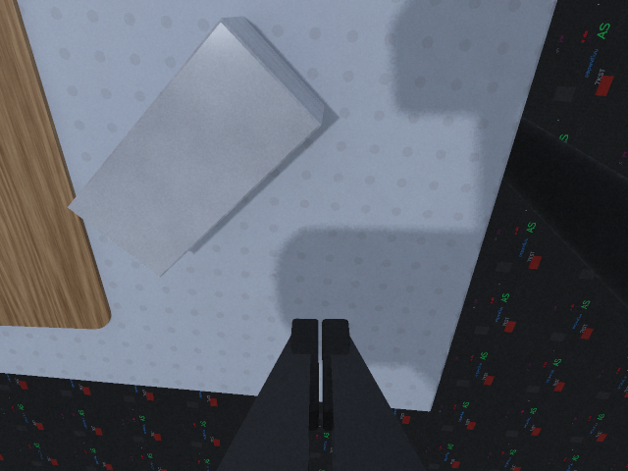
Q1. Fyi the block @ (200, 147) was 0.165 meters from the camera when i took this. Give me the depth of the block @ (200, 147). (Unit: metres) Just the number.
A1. 0.165

